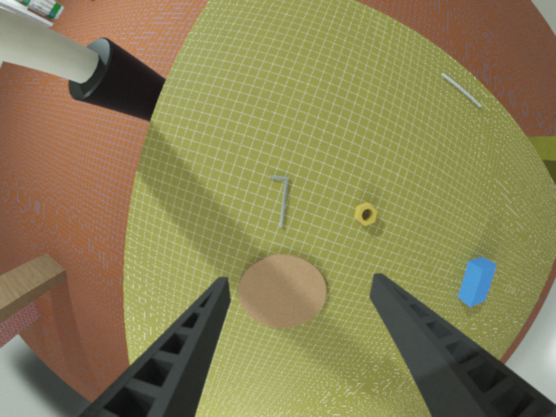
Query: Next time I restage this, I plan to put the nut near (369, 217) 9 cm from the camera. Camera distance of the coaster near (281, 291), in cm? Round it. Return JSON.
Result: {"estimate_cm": 22}
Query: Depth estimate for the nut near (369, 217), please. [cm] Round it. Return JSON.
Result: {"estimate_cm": 20}
